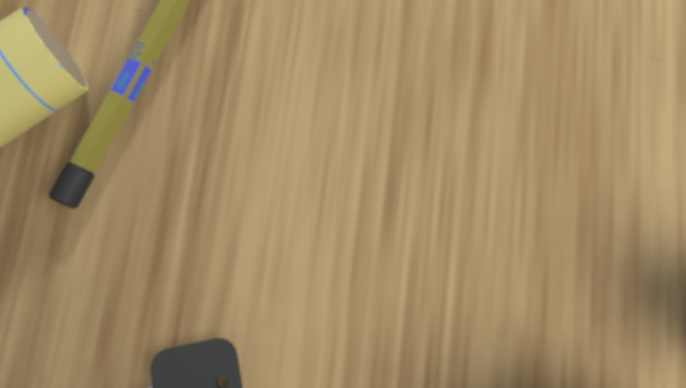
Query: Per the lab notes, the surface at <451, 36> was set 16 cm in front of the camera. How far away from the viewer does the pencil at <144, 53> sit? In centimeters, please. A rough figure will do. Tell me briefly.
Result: It's 15 cm away.
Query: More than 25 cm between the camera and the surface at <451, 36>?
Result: No.
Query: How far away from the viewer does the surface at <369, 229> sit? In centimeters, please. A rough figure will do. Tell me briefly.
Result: Depth: 15 cm.
